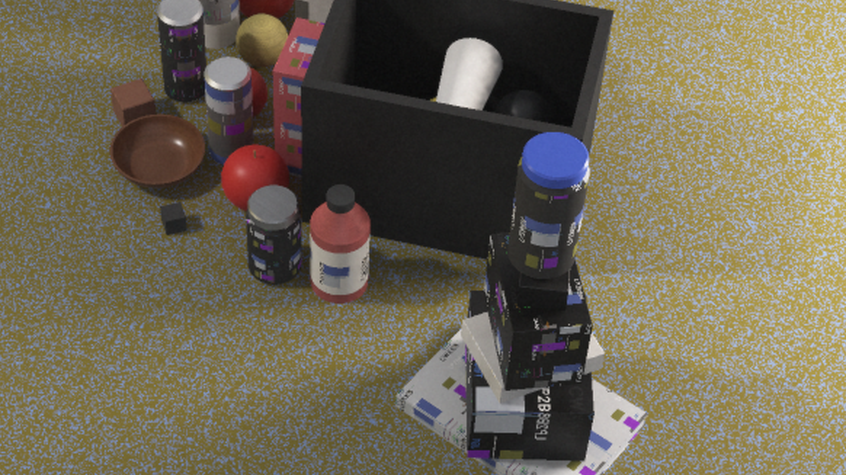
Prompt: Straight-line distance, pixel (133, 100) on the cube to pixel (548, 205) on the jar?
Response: Looks like 70 cm.

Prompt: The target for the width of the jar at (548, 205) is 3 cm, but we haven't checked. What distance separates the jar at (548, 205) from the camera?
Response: The camera is 167 cm from the jar at (548, 205).

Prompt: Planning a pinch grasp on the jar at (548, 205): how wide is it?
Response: Something like 6 cm.

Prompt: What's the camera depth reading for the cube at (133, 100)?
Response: The depth is 220 cm.

